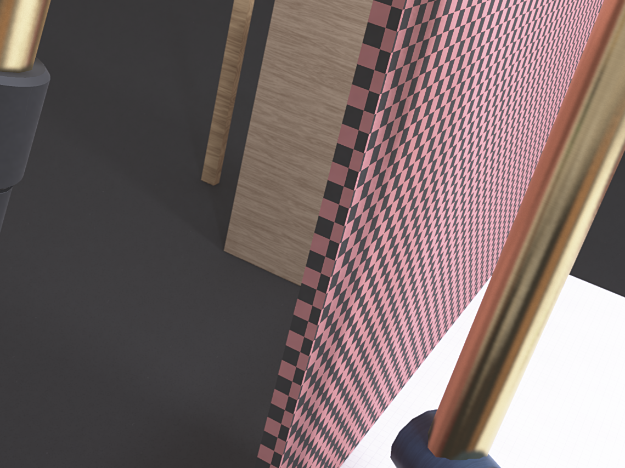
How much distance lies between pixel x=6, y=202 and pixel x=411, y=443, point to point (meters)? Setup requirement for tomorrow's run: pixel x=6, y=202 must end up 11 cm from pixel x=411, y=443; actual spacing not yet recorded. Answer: Roughly 0.436 m.
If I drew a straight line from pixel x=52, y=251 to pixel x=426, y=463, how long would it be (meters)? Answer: Roughly 1.885 m.
